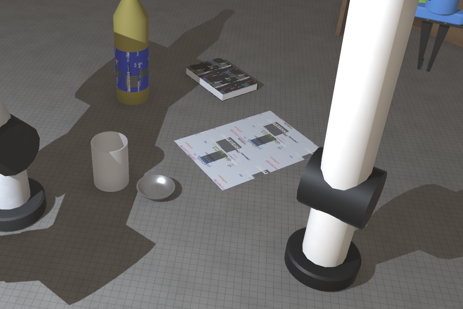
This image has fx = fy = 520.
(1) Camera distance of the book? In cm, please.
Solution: 148 cm.
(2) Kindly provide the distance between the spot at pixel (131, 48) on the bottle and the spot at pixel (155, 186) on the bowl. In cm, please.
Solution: 38 cm.
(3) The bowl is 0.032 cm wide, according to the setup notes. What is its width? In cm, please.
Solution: I think there's been a mix-up: it looks like 8 cm, not 0.032 cm.
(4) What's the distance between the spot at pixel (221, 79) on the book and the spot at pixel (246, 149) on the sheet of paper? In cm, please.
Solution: 31 cm.
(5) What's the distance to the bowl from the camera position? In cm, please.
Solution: 113 cm.
